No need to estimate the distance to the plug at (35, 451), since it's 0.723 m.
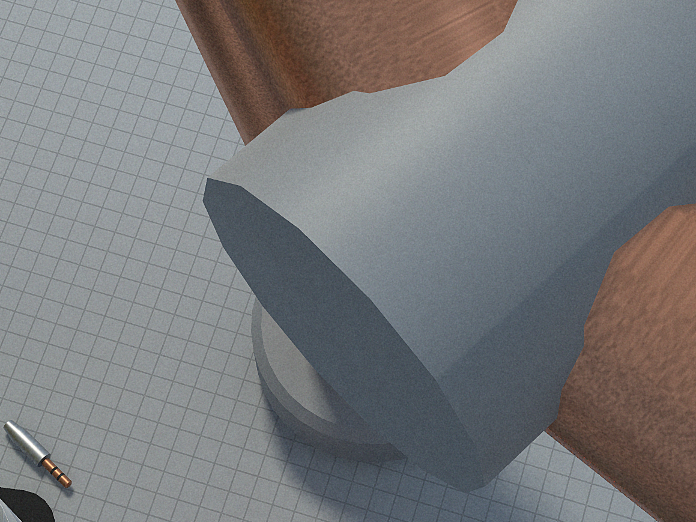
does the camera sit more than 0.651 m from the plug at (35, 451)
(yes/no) yes
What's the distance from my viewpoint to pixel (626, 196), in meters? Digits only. 0.298
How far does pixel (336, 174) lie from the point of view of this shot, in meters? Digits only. 0.294
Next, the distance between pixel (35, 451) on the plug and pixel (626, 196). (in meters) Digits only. 0.479
